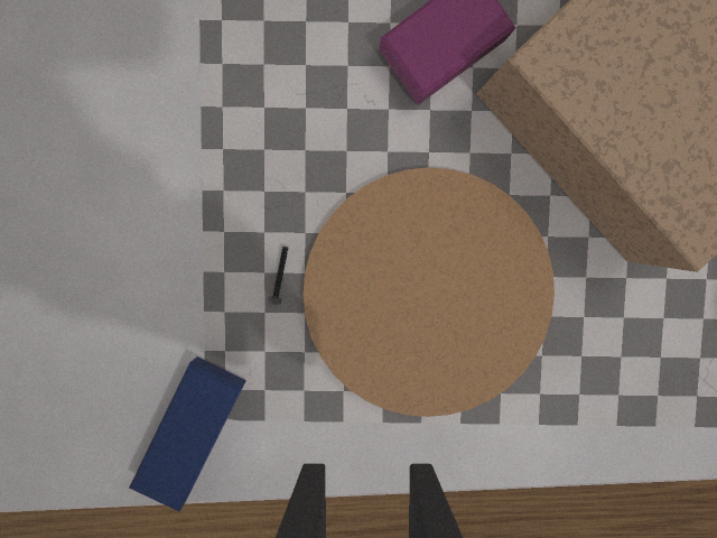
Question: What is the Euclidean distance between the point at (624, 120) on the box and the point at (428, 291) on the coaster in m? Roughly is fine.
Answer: 0.09m

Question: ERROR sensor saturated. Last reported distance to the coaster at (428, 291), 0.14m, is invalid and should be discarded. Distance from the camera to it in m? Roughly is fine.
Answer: 0.2m

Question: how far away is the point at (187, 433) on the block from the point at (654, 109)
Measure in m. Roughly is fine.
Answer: 0.2m

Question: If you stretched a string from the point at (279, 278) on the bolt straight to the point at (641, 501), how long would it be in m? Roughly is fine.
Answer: 0.91m

